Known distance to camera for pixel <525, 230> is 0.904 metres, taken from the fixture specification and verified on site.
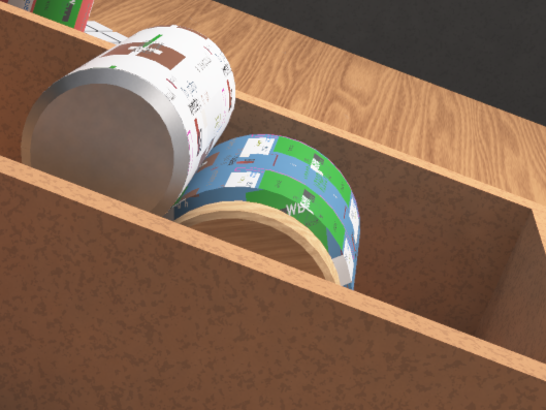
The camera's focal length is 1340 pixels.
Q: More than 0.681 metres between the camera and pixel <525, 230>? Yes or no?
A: Yes
